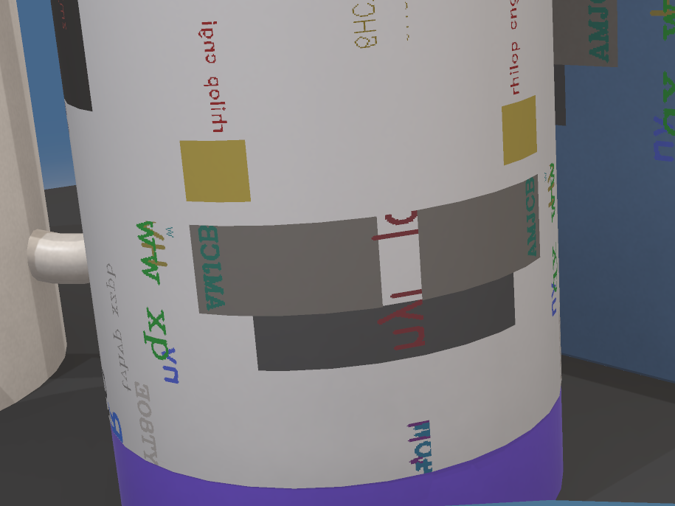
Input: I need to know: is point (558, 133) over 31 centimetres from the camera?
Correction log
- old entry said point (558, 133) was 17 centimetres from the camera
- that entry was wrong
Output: no
